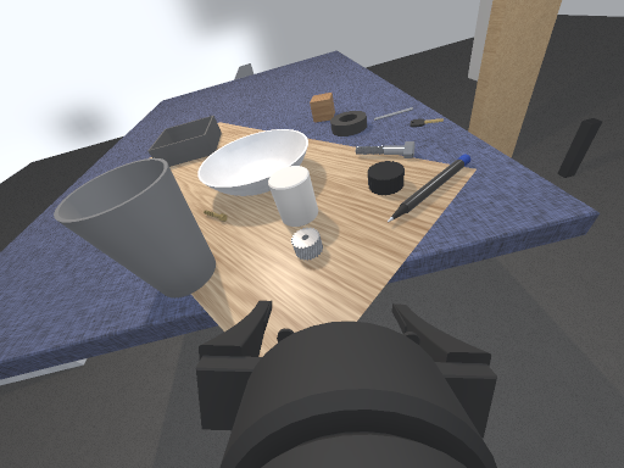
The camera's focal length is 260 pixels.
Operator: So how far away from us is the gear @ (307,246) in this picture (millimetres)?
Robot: 249
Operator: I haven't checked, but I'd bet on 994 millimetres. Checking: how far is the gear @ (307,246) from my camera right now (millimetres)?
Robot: 249
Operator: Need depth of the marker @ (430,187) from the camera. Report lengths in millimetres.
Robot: 284
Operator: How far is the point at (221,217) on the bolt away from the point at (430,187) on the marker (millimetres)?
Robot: 252
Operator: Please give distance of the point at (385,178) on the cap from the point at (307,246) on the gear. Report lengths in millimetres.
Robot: 125
